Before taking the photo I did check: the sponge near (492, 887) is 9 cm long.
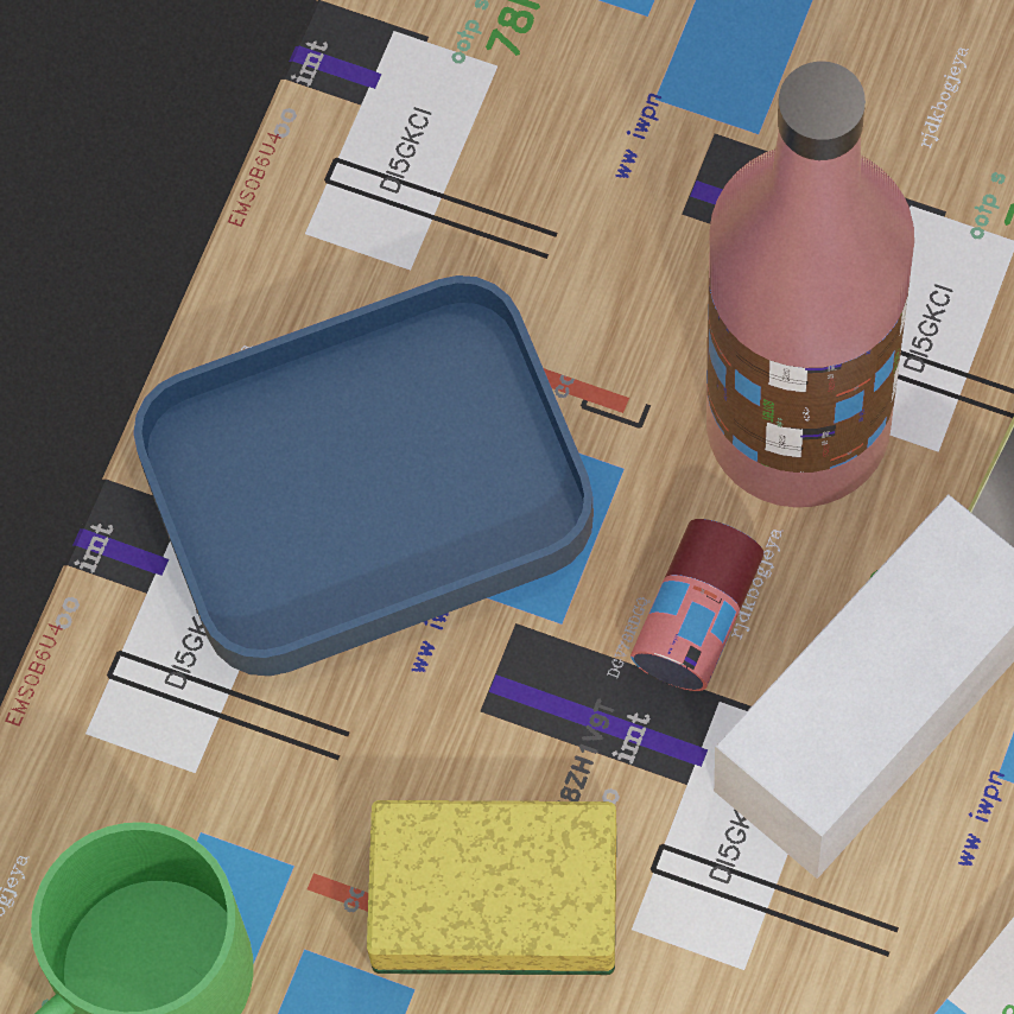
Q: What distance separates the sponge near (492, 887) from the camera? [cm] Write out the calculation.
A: True size ≈ 9.0 cm (from the question)
Endpoints: (370, 886), (616, 889)
Size in the image = √((616 - 370)² + (889 - 886)²) = 246 px
Focal length ≈ 4350 px
Distance from the camera = focal length × true size / size in the image = 4350 × 9.0 / 246 = 159.1 cm
